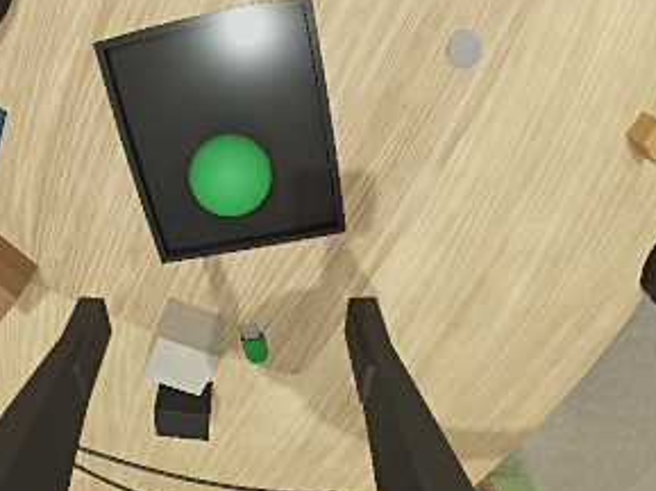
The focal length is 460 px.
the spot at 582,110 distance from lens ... 12 inches
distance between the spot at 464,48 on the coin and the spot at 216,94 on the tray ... 6.2 inches
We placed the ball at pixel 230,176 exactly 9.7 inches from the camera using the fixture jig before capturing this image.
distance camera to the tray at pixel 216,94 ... 10.5 inches
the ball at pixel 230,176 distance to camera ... 9.7 inches
